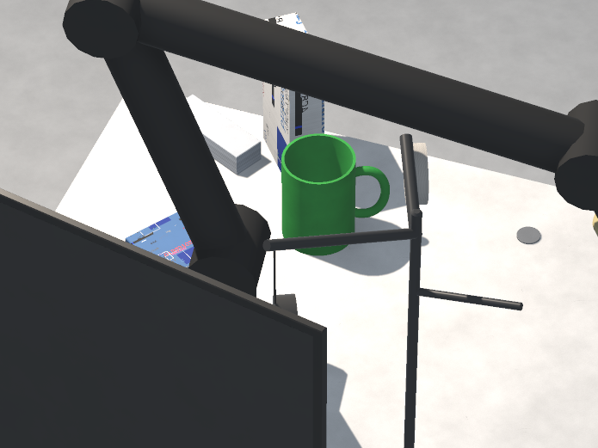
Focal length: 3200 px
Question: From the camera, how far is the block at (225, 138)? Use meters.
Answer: Approximately 3.5 metres.

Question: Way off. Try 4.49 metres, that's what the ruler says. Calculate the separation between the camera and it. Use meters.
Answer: 4.49 metres.

